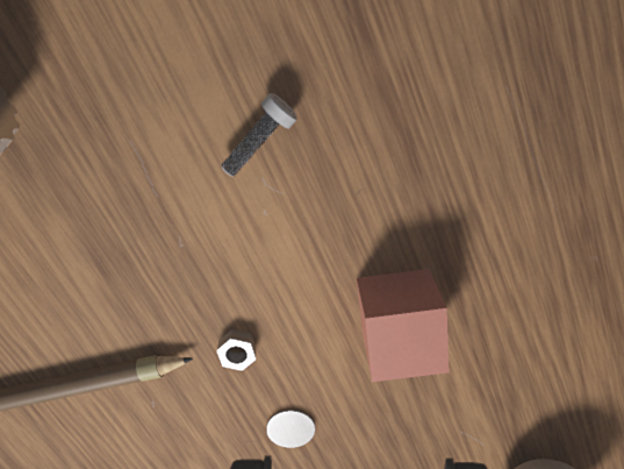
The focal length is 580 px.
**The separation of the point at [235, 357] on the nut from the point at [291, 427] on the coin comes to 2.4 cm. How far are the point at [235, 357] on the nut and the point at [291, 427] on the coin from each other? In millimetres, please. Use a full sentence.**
The 3D distance between the point at [235, 357] on the nut and the point at [291, 427] on the coin comes to 24 mm.

